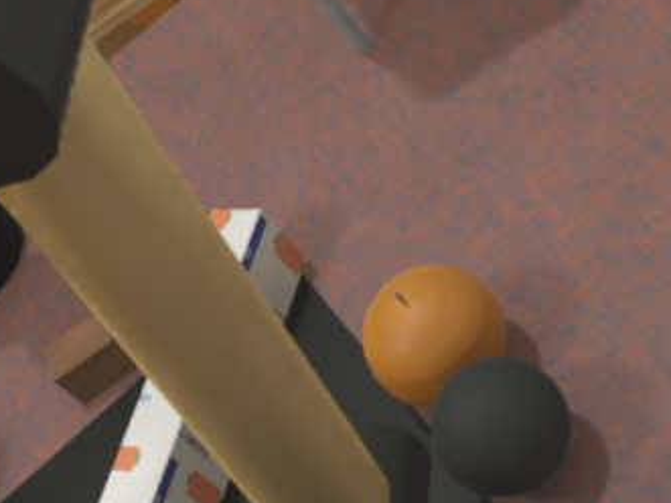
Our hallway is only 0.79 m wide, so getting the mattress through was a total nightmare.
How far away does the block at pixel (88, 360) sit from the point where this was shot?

0.979 m.

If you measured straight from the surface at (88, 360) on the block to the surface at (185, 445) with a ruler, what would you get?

0.12 m.

